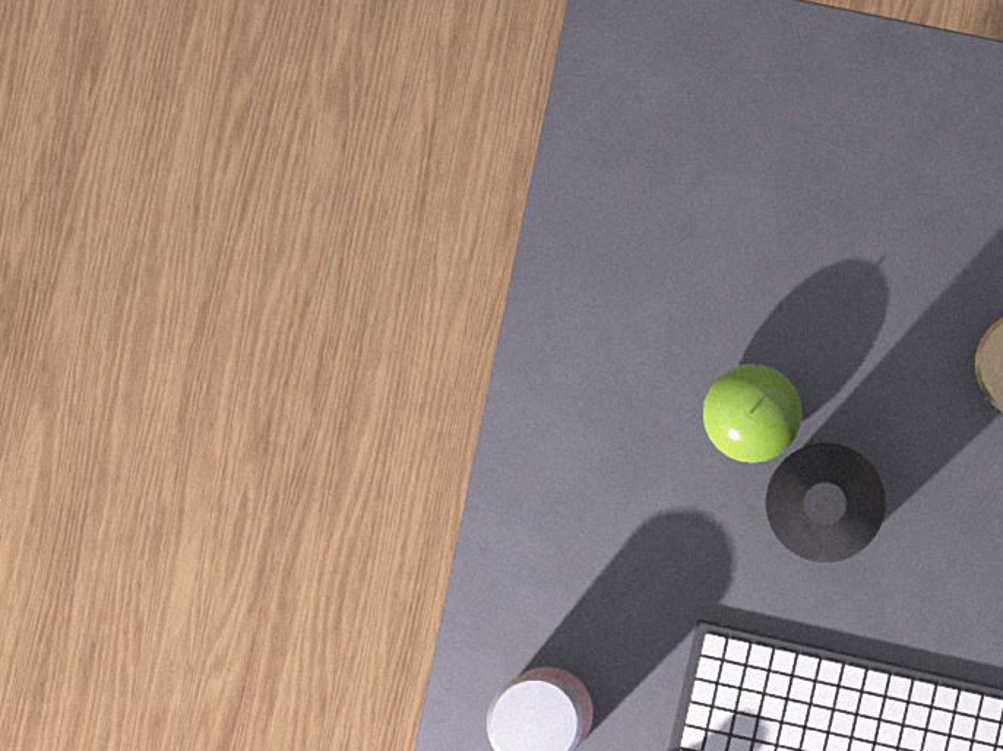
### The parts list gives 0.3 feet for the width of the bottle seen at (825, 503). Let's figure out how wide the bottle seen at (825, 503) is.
0.3 feet.

